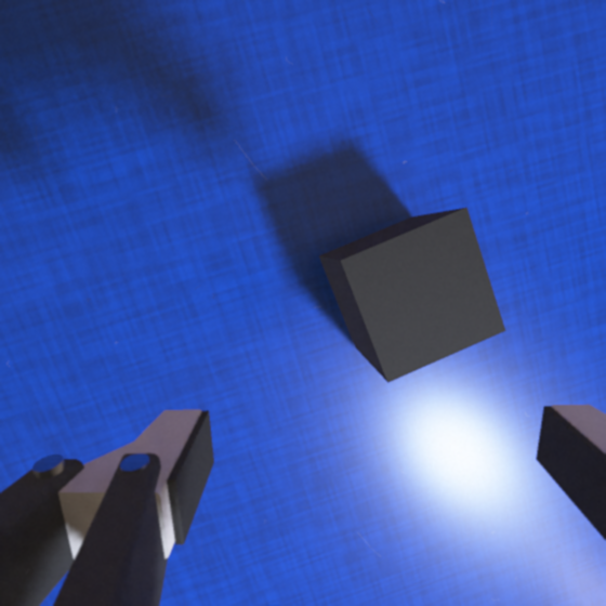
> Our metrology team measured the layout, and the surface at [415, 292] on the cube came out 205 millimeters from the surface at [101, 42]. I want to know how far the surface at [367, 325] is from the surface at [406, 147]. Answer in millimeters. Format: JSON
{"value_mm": 118}
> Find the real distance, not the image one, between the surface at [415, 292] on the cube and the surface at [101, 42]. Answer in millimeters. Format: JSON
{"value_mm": 205}
